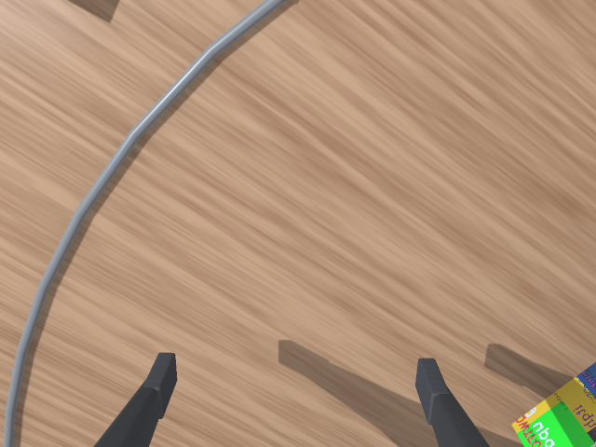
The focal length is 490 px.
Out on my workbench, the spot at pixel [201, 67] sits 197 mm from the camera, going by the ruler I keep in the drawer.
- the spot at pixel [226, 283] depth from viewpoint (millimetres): 235
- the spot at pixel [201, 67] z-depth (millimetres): 197
